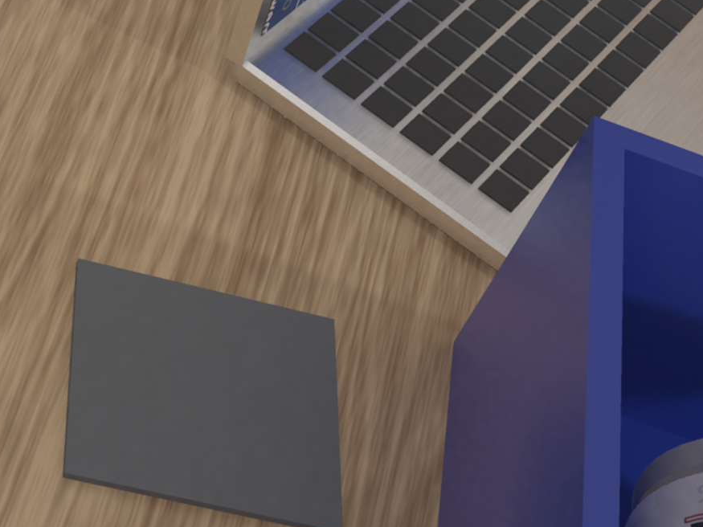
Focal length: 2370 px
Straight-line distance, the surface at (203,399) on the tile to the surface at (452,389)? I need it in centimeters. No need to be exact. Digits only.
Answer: 10
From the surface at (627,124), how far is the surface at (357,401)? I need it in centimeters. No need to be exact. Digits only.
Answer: 21
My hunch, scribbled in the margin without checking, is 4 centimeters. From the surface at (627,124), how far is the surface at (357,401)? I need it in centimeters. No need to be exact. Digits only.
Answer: 21
